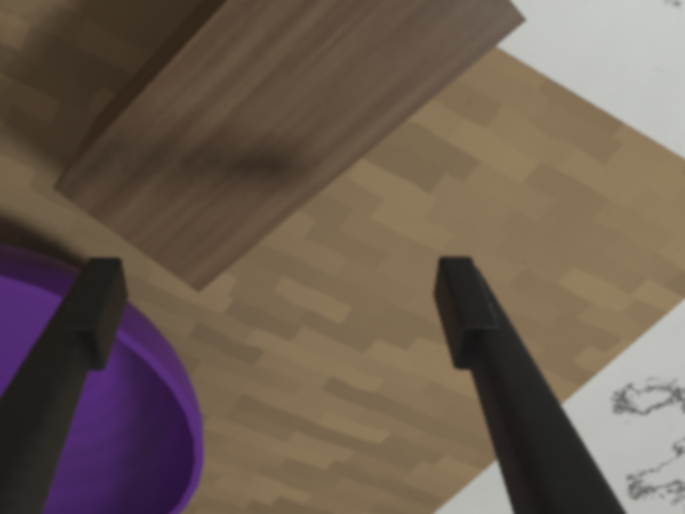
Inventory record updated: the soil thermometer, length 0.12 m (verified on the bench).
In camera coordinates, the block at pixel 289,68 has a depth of 0.14 m.
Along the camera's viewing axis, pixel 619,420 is 0.29 m out.
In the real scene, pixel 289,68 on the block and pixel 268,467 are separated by 0.21 m, point to point.
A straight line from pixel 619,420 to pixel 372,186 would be 0.16 m long.
